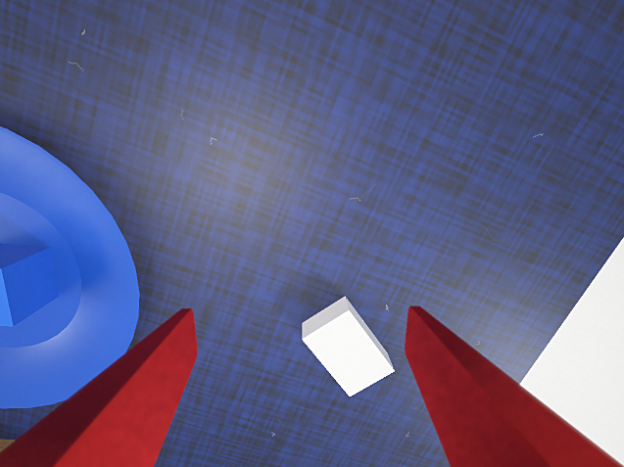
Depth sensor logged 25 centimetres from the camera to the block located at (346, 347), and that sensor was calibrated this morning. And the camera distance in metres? 0.25 m
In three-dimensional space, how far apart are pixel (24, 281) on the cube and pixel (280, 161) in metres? ~0.191 m
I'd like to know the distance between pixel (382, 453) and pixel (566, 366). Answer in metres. ~1.38 m
